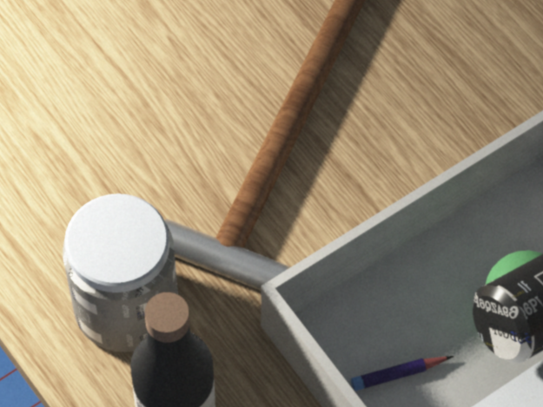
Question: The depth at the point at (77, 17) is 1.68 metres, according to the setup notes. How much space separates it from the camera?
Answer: 1.68 metres

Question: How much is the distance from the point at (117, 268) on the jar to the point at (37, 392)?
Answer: approximately 0.16 metres

